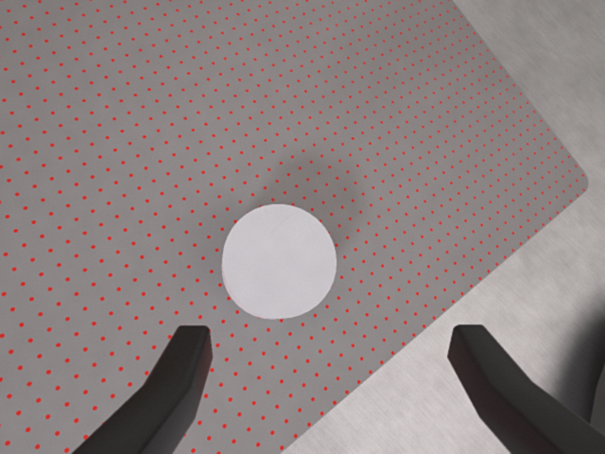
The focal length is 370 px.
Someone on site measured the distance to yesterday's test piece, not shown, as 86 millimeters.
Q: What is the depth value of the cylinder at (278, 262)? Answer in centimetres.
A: Approximately 16.8 cm.
